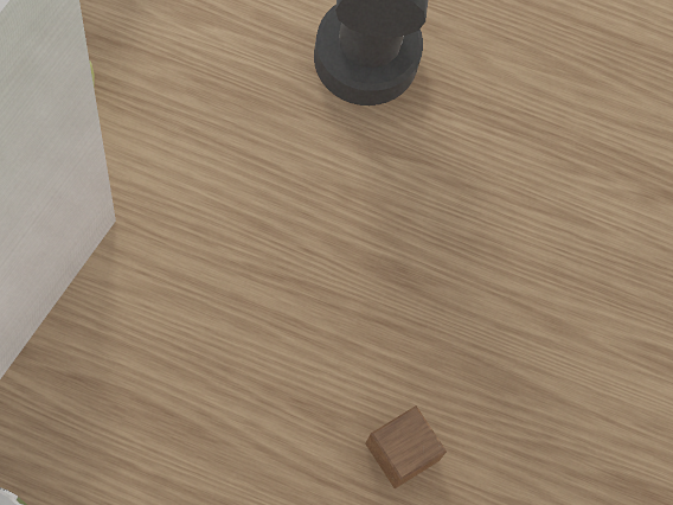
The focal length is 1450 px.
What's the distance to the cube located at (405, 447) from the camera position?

102.3 cm

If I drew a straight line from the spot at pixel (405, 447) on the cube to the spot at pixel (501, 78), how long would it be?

32.1 cm

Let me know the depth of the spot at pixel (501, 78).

116.7 cm

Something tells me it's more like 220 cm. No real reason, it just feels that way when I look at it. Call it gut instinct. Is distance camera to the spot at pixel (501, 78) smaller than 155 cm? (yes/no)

yes

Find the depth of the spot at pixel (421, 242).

111.6 cm

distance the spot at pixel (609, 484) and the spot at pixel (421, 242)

22.6 cm

